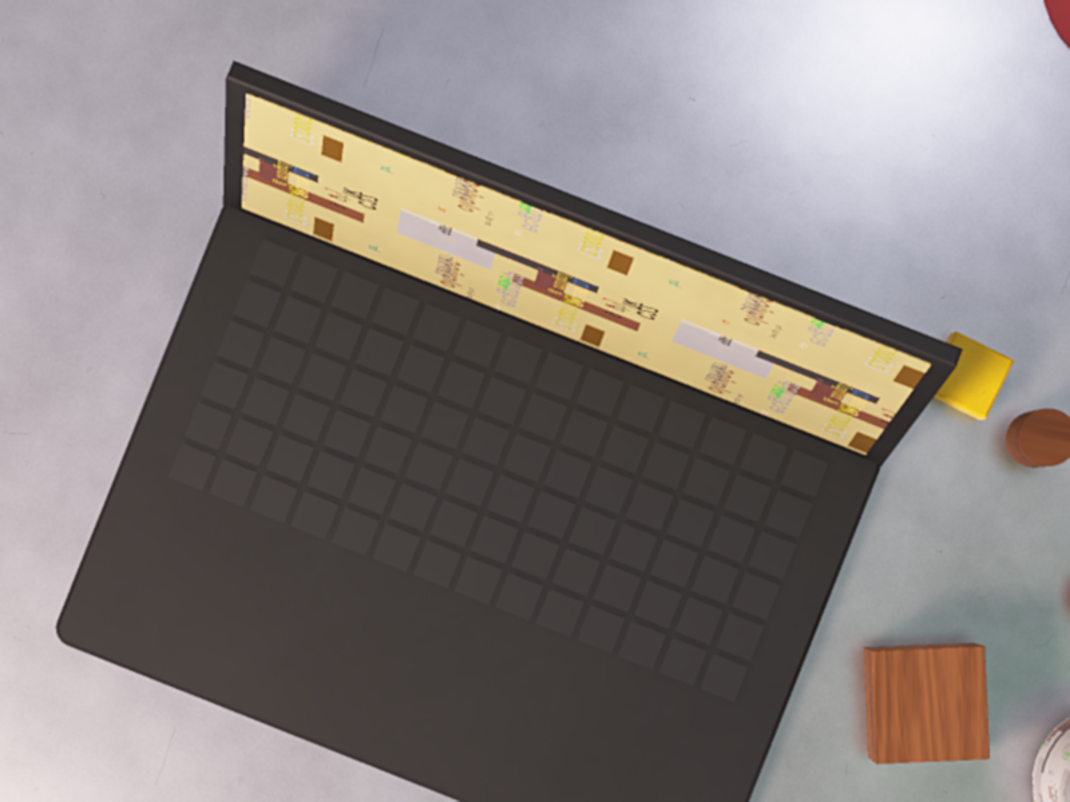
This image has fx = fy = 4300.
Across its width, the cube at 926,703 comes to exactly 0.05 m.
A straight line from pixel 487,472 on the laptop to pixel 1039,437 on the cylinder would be 0.23 m long.
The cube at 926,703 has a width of 0.05 m.
